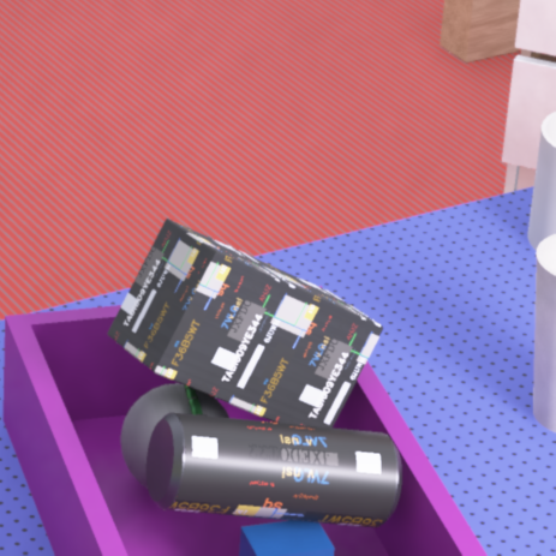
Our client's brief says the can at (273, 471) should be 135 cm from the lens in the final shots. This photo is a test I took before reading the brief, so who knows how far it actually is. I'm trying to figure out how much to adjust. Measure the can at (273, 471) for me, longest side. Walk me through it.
Depth ≈ 148.9 cm
Endpoints: (146, 459), (400, 482)
Size in pixels = √((400 − 146)² + (482 − 459)²) = 255 px
Focal length ≈ 2710 px
True size = depth × size in pixels / focal length = 148.9 × 255 / 2710 = 14.0 cm
